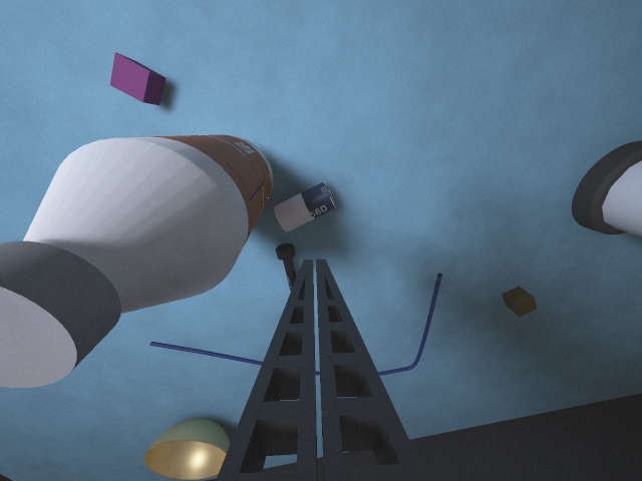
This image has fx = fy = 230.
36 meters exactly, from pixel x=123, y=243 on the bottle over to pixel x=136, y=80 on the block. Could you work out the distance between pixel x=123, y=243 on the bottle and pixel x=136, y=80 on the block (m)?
I think there's been a mix-up: it looks like 0.157 meters, not 36 meters.

